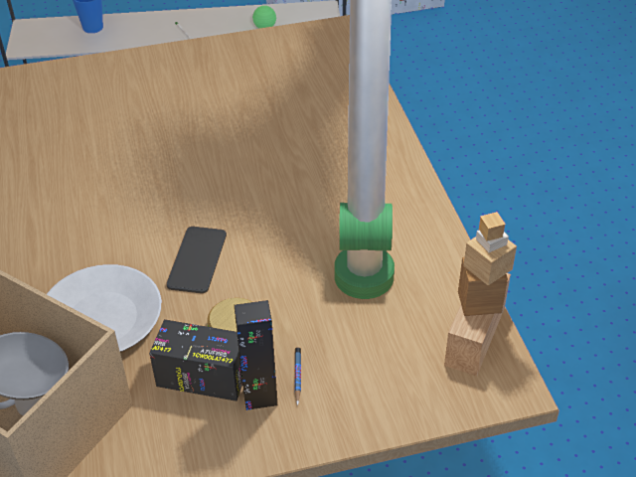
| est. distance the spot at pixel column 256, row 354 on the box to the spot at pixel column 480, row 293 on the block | 0.3 m |
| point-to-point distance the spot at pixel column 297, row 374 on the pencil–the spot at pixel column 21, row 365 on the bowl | 0.4 m |
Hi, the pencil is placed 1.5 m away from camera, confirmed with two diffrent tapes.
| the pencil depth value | 1.5 m |
